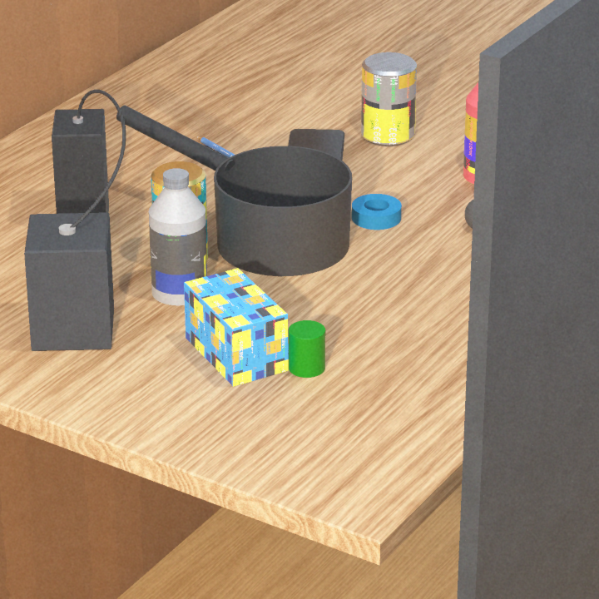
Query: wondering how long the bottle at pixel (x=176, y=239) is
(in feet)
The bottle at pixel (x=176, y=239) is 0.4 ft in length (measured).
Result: 0.4
